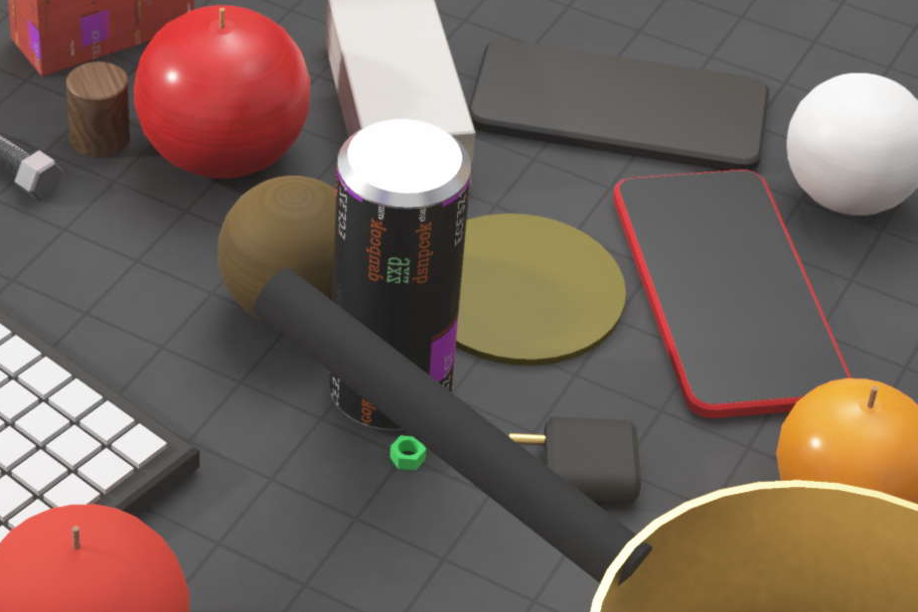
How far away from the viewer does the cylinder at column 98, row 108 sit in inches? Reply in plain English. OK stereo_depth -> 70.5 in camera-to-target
Using the given value, 70.5 in.
